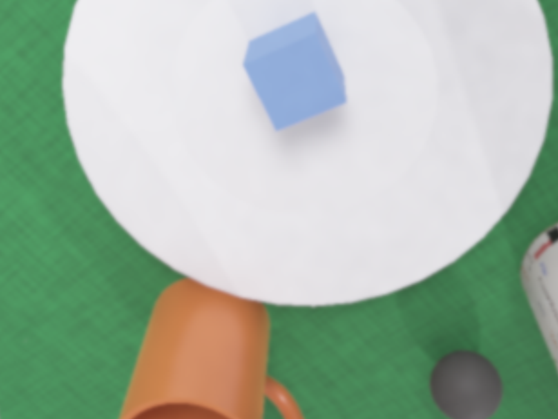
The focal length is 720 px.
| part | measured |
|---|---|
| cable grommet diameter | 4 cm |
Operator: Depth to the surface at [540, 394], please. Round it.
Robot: 44 cm
